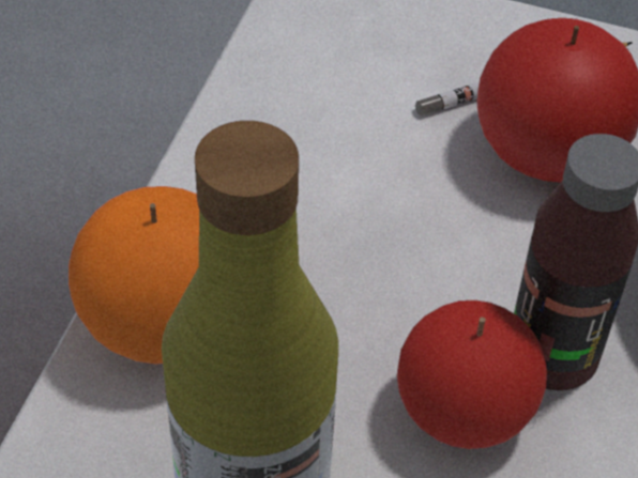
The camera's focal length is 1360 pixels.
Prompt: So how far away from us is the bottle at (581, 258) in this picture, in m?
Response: approximately 0.547 metres

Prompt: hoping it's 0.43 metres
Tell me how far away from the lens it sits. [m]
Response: approximately 0.547 metres

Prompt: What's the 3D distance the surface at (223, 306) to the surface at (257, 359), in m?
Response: approximately 0.022 metres

